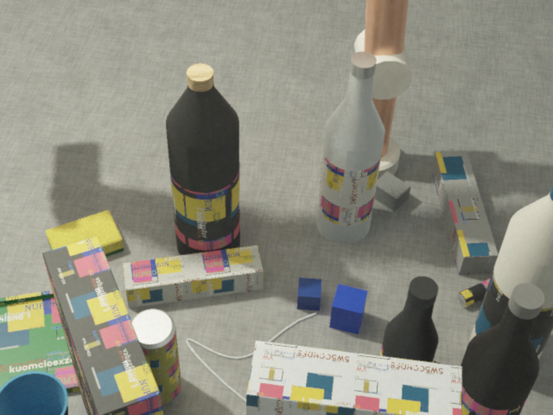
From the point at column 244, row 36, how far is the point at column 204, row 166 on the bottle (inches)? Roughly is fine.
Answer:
Straight line: 21 inches.
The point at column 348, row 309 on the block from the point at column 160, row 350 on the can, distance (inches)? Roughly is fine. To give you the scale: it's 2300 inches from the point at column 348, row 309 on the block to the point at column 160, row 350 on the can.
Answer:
2300 inches can't be right. It looks like about 10 inches.
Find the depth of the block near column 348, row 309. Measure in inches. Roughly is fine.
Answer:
The block near column 348, row 309 sits about 45 inches away.
